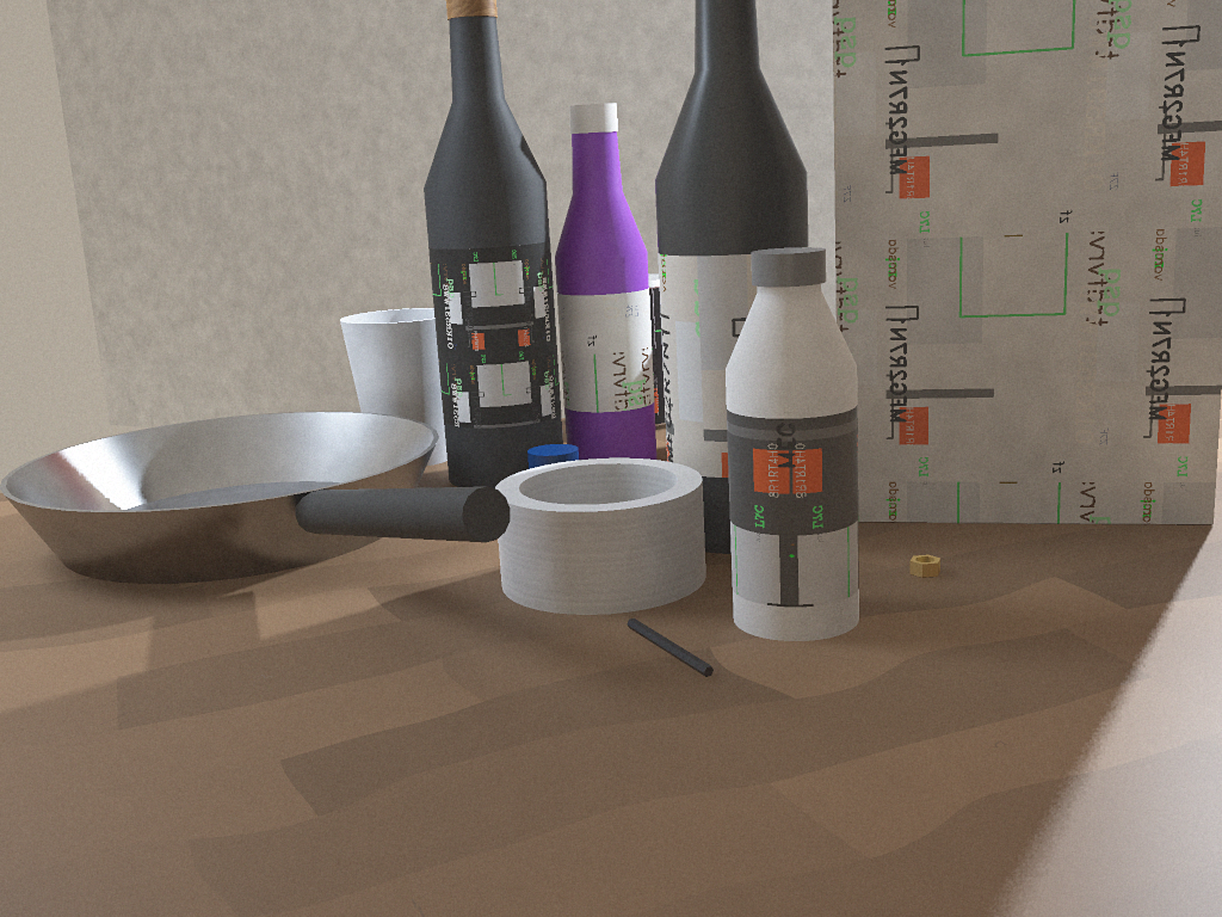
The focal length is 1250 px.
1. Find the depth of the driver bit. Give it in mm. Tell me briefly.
Roughly 510 millimetres.
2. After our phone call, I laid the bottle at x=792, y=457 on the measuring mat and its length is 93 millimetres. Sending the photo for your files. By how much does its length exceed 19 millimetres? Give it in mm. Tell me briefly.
That comes to 74 millimetres.
